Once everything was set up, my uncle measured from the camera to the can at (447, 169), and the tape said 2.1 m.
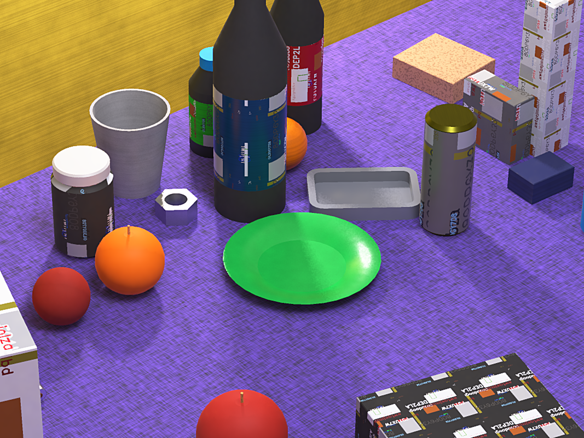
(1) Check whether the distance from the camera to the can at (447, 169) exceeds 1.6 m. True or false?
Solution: true
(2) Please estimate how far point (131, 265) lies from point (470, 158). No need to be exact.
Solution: 0.4 m
